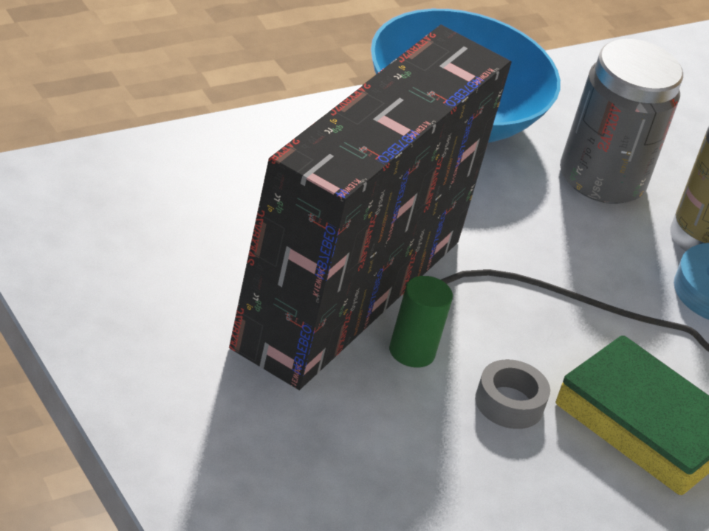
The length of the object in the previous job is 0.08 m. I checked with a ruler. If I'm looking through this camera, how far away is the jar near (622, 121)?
Its depth is about 1.58 m.
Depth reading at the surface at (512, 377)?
About 1.45 m.
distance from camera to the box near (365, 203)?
It's 1.34 m away.
